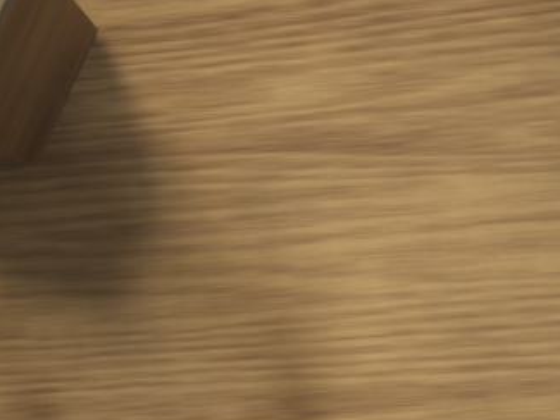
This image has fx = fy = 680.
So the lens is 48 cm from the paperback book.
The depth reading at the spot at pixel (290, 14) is 21 cm.
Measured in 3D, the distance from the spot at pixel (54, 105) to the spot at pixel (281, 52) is 7 cm.
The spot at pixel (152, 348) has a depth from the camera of 20 cm.
